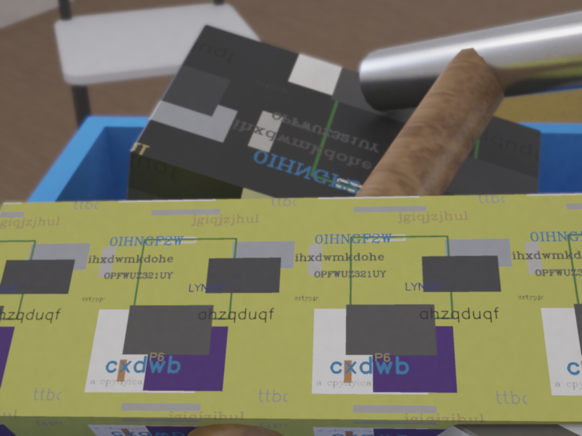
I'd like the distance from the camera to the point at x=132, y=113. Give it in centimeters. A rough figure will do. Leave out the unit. 277
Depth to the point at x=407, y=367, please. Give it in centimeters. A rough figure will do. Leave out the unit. 24
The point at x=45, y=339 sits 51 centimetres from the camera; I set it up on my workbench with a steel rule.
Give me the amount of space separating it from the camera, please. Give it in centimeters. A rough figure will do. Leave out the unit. 51
